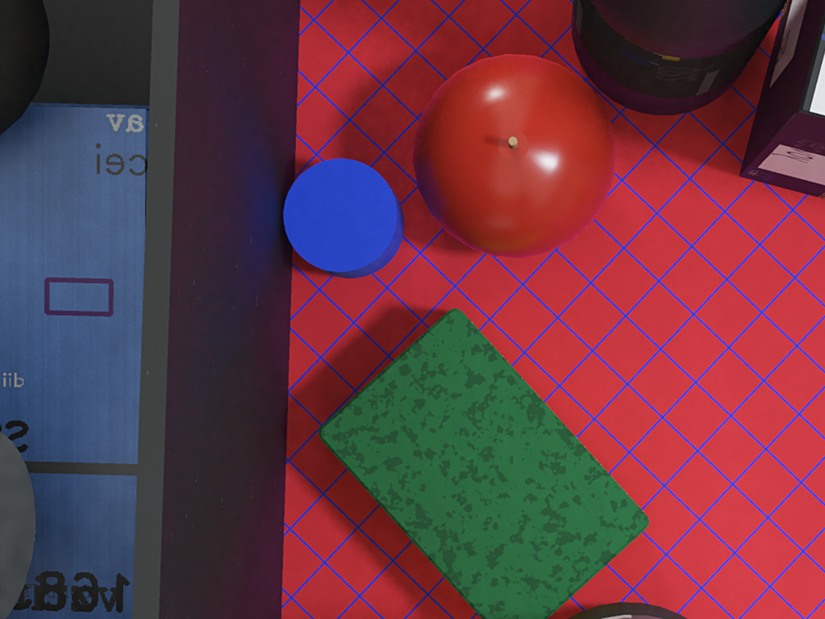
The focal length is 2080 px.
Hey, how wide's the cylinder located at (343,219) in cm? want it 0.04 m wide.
3.9cm.
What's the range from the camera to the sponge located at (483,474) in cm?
63.8cm.
